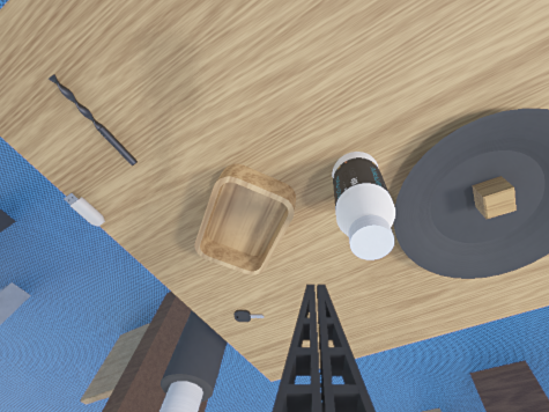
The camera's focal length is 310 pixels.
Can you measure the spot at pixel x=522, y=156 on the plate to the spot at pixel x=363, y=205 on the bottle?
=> 0.179 metres
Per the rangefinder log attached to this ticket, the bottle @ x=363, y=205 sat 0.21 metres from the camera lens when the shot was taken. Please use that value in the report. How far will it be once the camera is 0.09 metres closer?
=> 0.12 metres
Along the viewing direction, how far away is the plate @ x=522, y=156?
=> 0.26 metres
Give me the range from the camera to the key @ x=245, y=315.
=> 0.413 metres
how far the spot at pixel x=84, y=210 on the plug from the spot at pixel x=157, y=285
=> 1.461 metres
